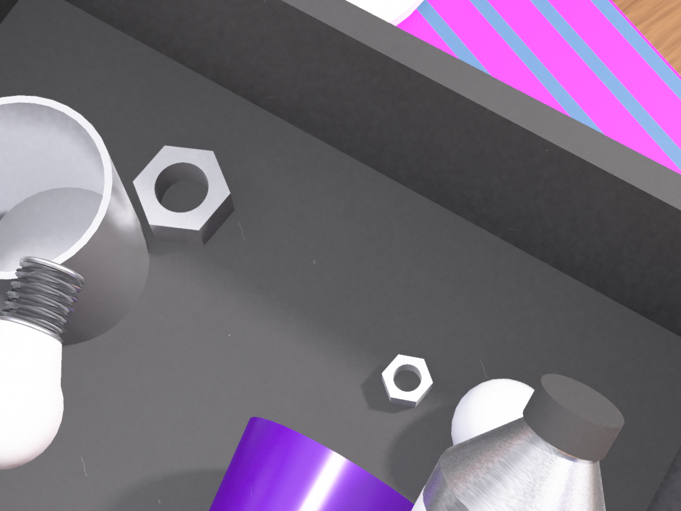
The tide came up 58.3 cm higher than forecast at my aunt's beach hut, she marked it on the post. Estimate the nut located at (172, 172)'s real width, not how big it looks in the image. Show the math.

Distance from the camera ≈ 61.0 cm
Edge pixels: (144, 211), (224, 179)
Apparent size = √((224 − 144)² + (211 − 179)²) = 86 px
Focal length ≈ 1370 px
Physical size = distance from the camera × apparent size ÷ focal length = 61.0 × 86 ÷ 1370 = 3.8 cm
